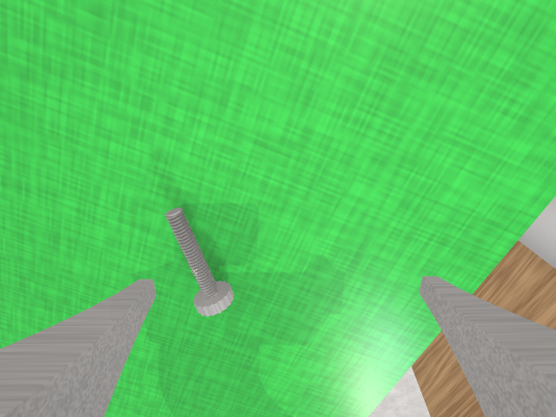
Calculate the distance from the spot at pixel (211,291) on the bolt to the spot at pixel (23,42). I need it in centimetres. Around 19 centimeters
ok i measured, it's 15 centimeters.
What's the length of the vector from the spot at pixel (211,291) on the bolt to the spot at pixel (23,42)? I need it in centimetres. 15 centimeters
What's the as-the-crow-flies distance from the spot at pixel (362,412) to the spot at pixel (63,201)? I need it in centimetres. Around 25.2 centimeters
